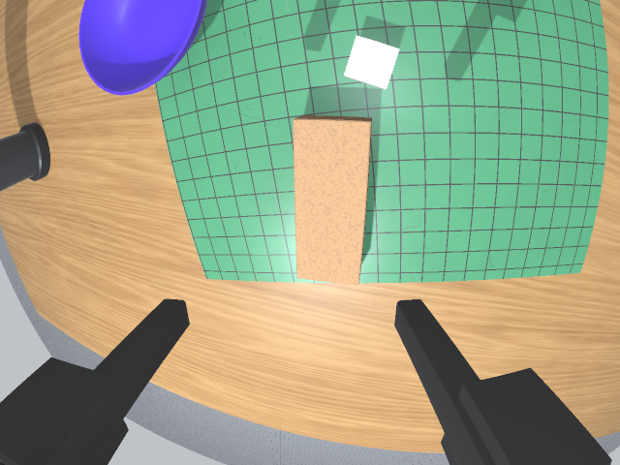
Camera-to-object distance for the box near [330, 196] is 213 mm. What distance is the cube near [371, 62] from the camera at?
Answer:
169 mm.
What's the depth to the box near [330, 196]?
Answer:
213 mm.
